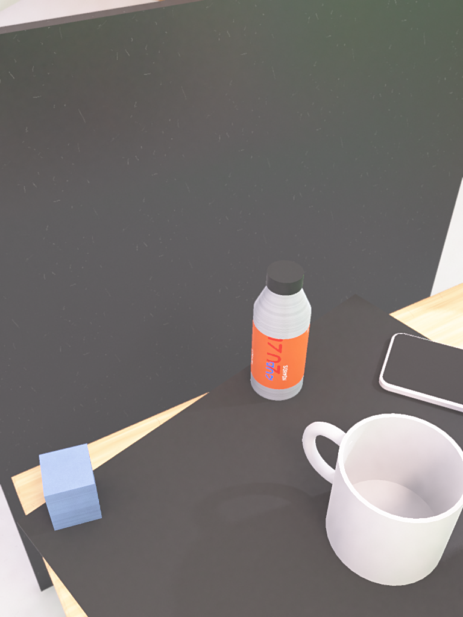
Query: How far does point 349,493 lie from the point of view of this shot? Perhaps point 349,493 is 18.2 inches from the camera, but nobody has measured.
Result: approx. 17.2 inches
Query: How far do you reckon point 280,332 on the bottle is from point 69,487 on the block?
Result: approx. 8 inches
